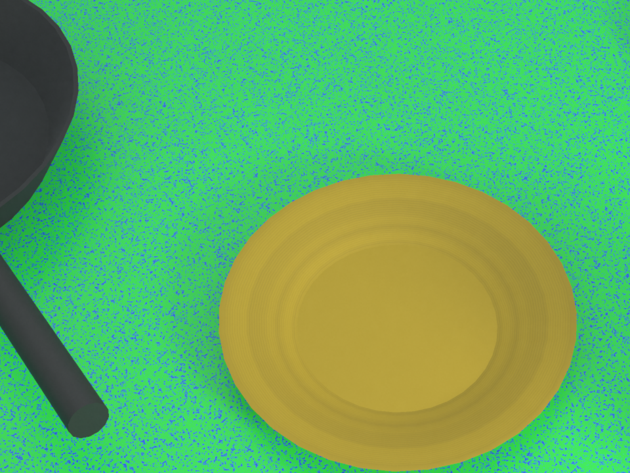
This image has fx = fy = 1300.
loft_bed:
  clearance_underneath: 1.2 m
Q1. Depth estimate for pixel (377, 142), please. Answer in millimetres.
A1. 832 mm

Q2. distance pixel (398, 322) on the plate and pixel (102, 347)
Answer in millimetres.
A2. 170 mm

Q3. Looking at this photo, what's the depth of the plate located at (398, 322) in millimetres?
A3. 742 mm

